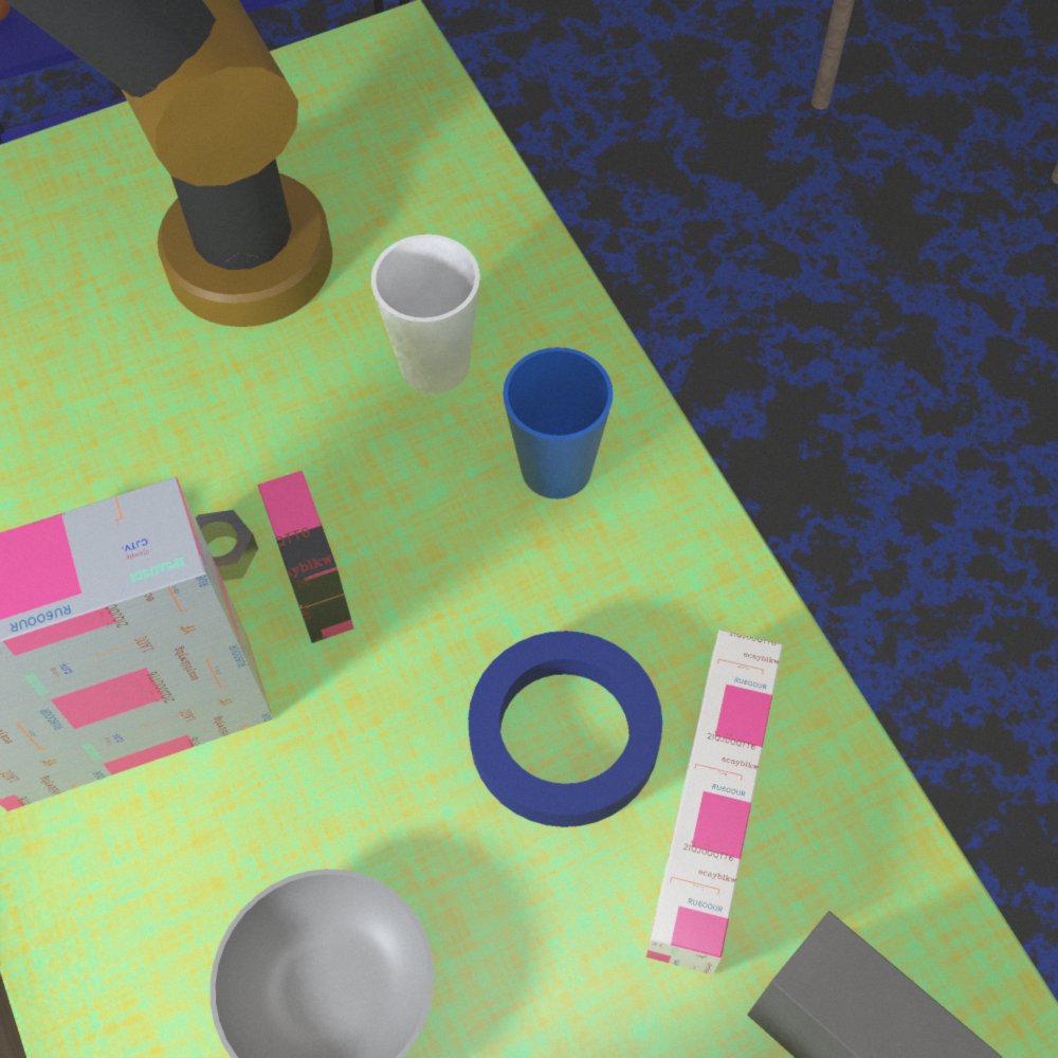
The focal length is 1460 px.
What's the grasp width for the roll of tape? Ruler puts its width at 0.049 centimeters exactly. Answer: 0.049 centimeters can't be right. It looks like about 11.1 centimeters.
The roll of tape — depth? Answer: The roll of tape sits about 86 centimeters away.
